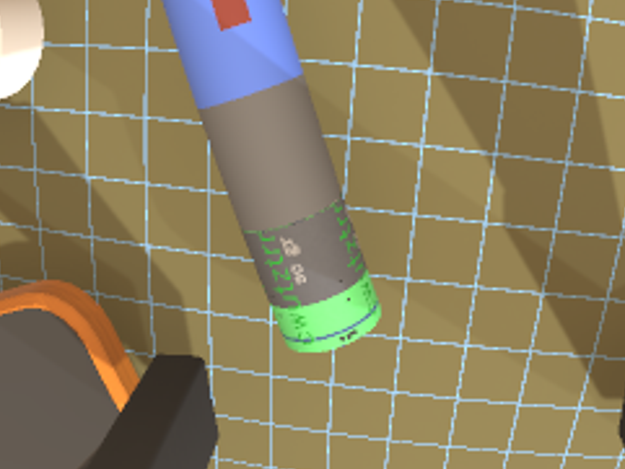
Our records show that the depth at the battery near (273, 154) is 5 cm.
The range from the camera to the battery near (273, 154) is 5 cm.
